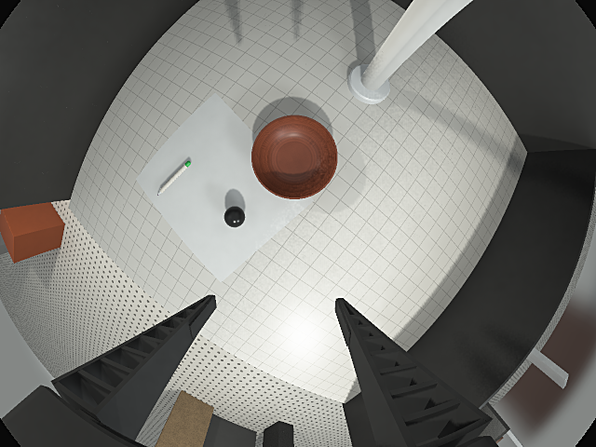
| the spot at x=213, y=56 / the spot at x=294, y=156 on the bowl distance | 30.1 cm |
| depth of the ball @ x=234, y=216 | 38 cm |
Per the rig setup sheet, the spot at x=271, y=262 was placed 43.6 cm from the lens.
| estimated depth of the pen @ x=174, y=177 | 39.3 cm |
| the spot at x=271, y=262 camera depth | 43.6 cm |
